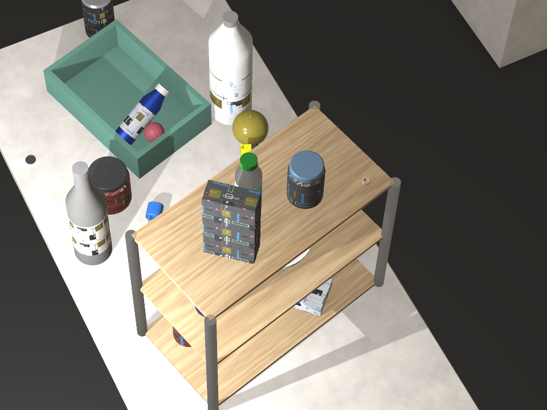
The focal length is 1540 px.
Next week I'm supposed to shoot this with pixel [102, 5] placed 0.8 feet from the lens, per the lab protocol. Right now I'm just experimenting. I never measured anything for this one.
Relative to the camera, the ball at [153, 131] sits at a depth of 10.4 feet.
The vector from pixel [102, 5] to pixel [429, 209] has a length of 3.5 feet.
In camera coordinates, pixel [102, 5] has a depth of 10.6 feet.
